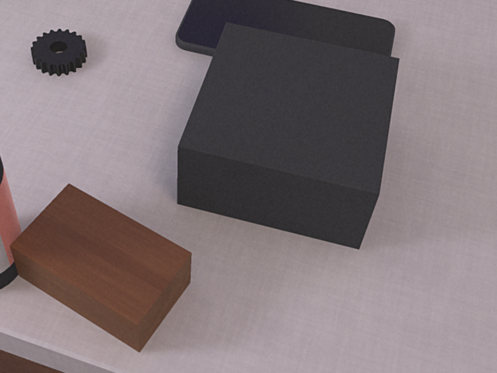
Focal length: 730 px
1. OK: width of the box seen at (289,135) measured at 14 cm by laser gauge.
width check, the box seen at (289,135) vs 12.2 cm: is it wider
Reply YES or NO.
YES
